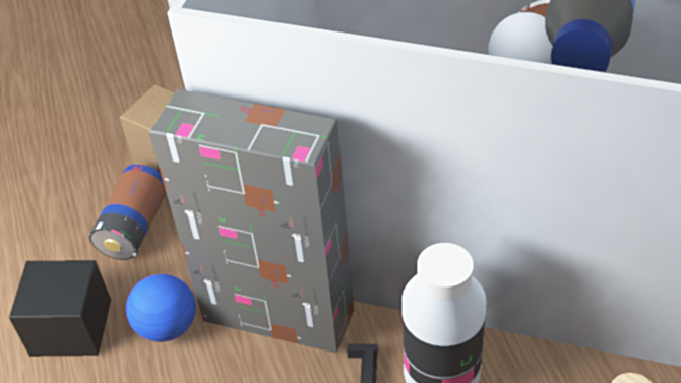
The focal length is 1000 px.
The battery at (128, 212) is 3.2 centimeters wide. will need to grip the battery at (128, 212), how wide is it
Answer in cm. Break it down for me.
Physical size ≈ 3.2 cm (your figure)
Answer: 3.2 cm
